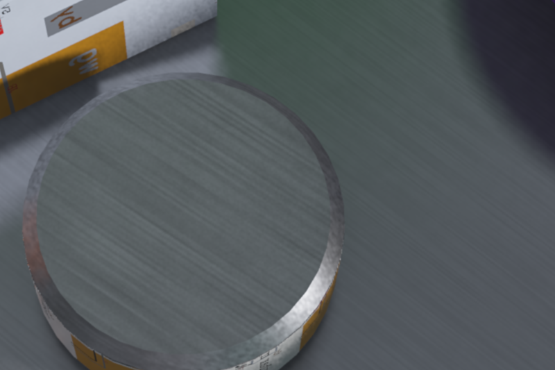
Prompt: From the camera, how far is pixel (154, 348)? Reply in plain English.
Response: I'd say 43.7 cm.

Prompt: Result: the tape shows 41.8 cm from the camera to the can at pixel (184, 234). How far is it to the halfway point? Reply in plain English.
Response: Going by the figure you gave, it's 20.9 cm.

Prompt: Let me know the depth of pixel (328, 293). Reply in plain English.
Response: 42.4 cm from the camera.

